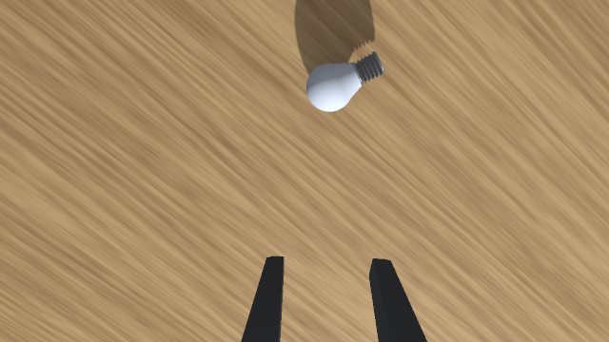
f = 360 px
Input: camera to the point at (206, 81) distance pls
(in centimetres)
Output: 21.6 cm
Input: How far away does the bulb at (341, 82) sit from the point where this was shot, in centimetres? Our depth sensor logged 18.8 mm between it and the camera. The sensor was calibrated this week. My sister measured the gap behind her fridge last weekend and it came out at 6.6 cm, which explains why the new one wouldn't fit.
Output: About 18.8 cm, going by the photo. Is 18.8 mm a typo?
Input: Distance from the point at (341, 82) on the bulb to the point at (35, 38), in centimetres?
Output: 18.6 cm
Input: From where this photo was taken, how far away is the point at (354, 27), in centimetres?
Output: 20.2 cm
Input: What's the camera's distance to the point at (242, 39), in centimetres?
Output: 20.8 cm
